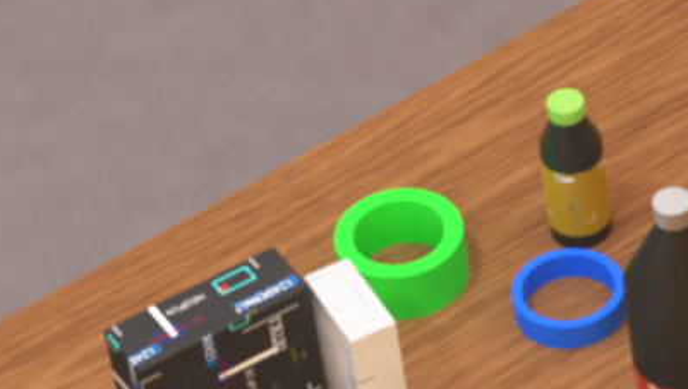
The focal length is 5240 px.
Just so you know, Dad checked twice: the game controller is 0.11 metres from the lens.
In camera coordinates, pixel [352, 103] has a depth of 5.52 metres.
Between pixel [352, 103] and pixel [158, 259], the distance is 1.2 metres.
